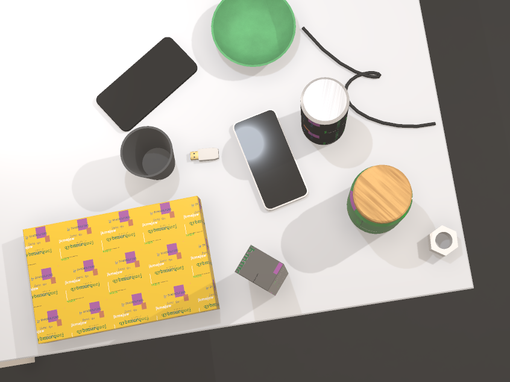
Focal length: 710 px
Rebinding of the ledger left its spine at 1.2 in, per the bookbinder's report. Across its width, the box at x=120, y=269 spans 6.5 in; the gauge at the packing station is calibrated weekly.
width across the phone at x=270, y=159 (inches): 2.7
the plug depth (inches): 41.7
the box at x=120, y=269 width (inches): 6.5
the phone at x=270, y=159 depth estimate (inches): 41.6
